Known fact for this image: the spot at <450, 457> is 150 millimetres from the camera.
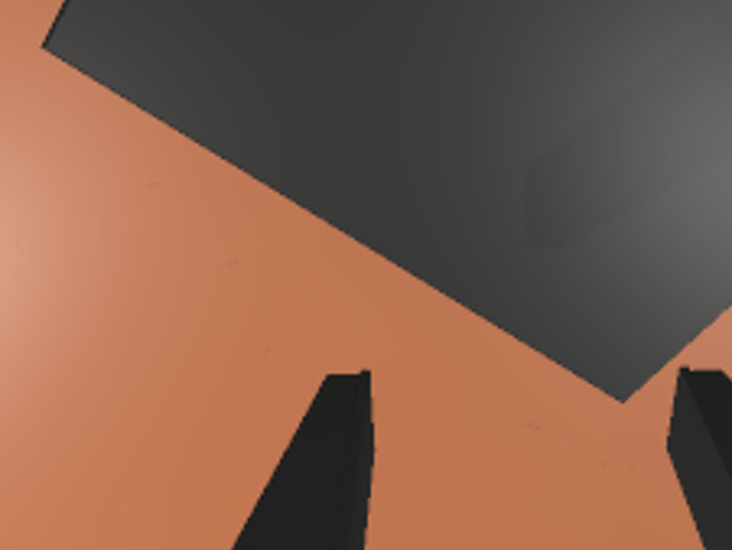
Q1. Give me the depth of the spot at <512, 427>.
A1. 145 millimetres

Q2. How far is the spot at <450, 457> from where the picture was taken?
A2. 150 millimetres

